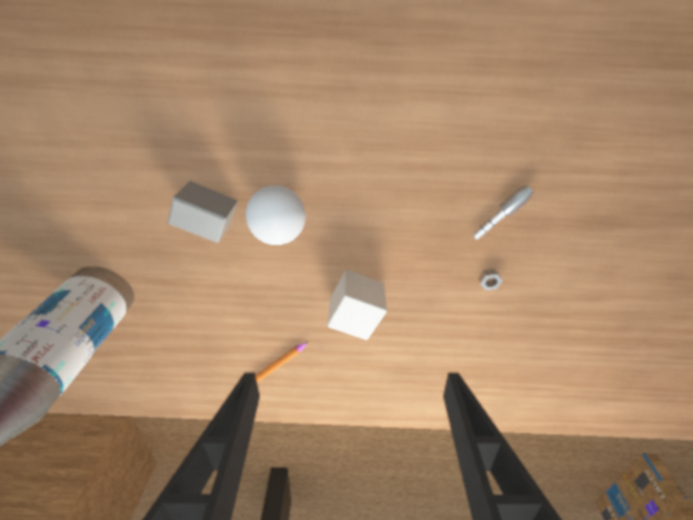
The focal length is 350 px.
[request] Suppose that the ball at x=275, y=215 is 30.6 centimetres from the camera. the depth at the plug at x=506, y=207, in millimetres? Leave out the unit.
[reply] 338
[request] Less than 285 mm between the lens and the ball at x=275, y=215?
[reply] No
